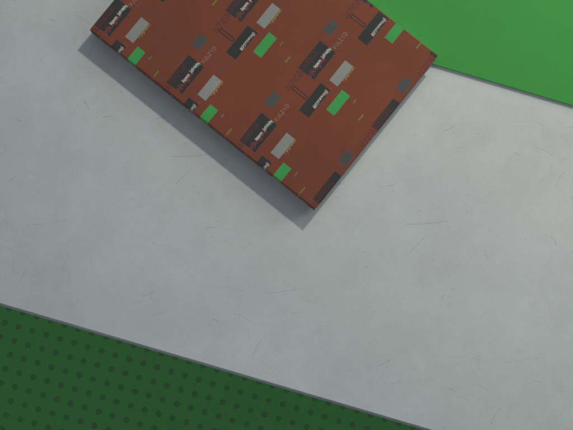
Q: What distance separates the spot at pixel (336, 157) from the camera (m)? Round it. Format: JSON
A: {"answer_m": 0.78}
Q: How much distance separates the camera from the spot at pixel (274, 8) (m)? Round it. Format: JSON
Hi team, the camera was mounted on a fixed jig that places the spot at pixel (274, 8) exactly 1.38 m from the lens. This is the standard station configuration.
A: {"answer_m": 1.38}
